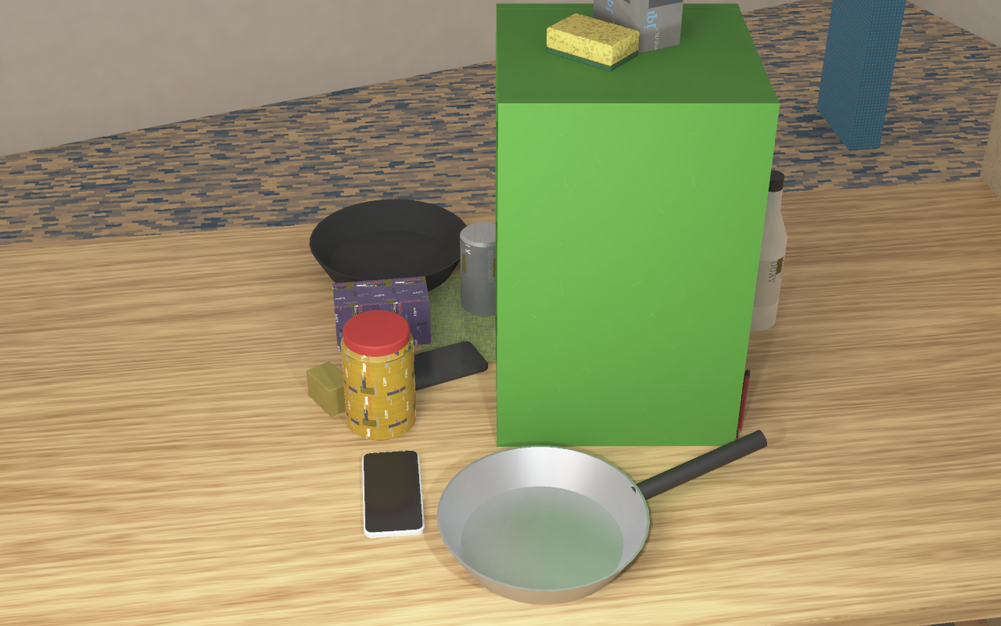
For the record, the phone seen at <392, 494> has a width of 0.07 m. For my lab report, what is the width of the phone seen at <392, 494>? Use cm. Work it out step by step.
Physical size ≈ 7.0 cm (your figure)
No estimate is needed, so the answer is 7.0 cm.
